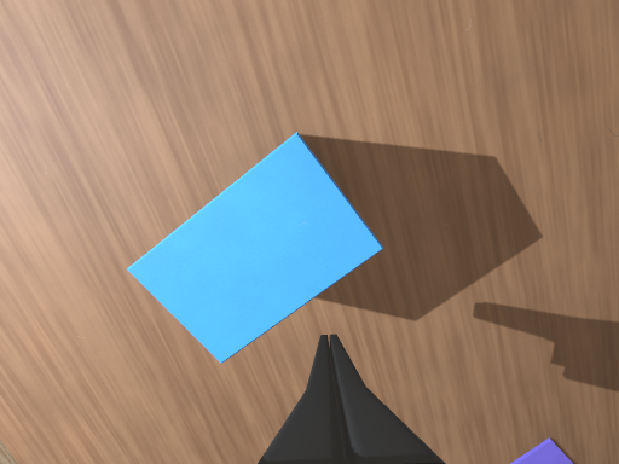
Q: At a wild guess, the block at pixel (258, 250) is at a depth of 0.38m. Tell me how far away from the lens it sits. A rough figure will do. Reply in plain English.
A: Close to 0.13m.
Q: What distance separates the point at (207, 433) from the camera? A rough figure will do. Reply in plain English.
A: Somewhere near 0.26m.
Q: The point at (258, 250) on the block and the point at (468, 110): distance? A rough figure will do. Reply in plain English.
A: About 0.15m, straight-line.
